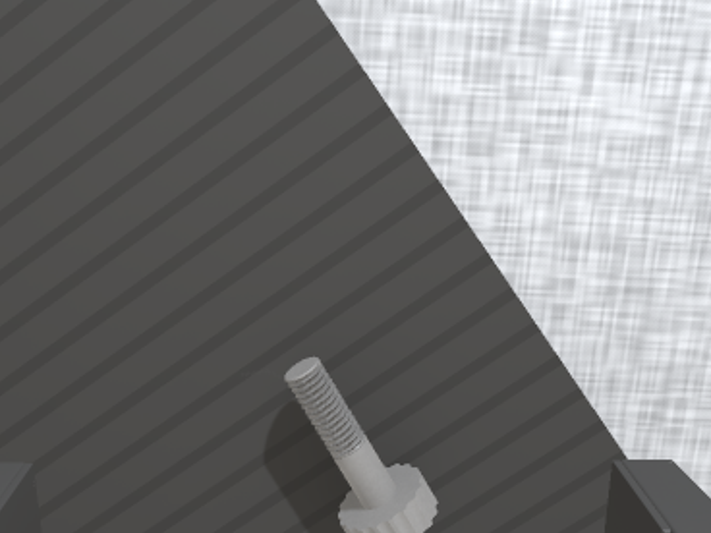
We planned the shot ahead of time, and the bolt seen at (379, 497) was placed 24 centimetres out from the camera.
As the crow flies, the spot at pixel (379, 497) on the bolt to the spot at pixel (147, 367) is 8.8 centimetres.
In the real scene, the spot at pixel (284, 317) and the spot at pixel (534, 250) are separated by 8.6 centimetres, point to point.
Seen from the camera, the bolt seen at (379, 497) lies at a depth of 24 centimetres.
